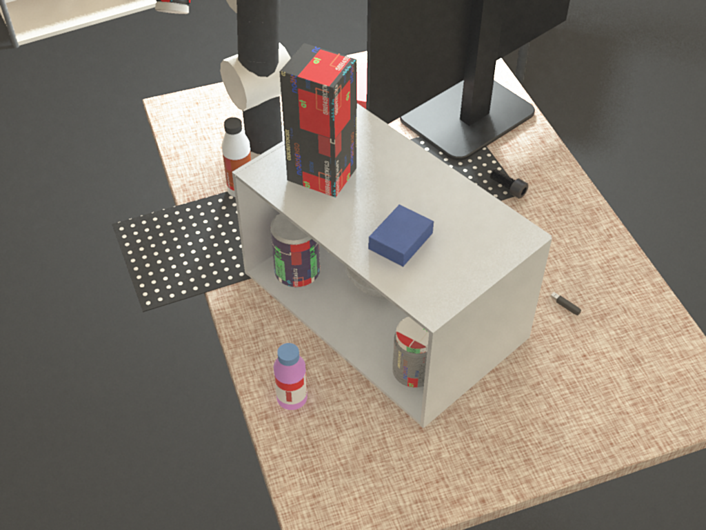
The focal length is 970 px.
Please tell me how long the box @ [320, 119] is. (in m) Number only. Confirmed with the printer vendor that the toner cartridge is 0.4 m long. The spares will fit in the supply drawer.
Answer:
0.21
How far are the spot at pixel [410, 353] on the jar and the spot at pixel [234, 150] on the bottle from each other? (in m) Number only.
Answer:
0.49
